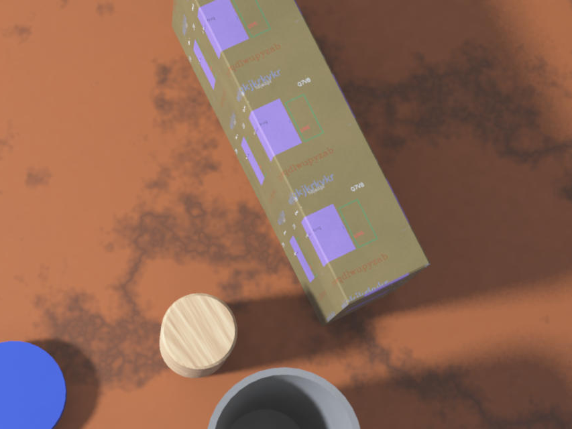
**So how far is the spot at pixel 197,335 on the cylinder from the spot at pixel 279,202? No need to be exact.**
Roughly 7 cm in a straight line.

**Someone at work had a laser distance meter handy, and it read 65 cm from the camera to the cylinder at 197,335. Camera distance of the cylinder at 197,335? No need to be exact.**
Based on your figure, 65 cm.

